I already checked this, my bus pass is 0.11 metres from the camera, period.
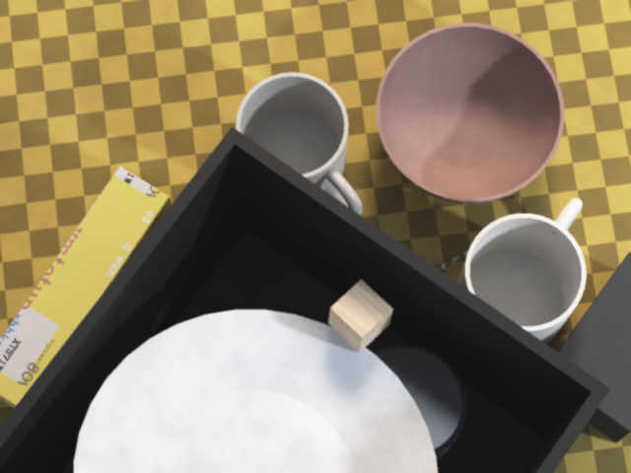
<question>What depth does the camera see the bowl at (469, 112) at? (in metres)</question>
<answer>1.36 metres</answer>
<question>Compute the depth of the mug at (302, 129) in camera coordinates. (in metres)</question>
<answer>1.36 metres</answer>
